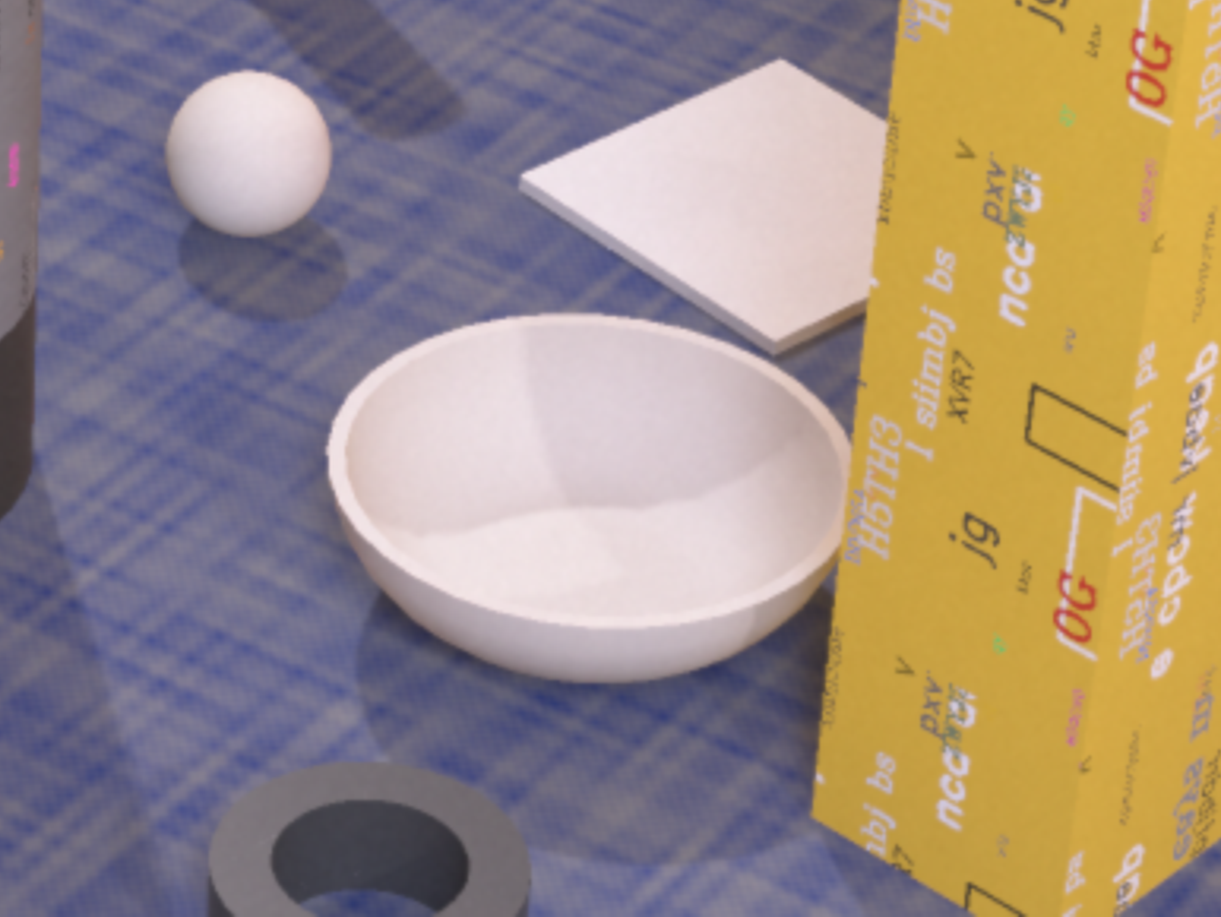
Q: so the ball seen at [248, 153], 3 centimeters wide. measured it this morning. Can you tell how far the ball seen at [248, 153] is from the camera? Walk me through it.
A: True span ≈ 3.0 cm (as stated)
Edge pixels: (169, 154), (330, 154)
Span in the image = 330 - 169 = 161 px
Focal length ≈ 6070 px
Distance = focal length * true span / span in the image = 6070 * 3.0 / 161 = 113.1 cm
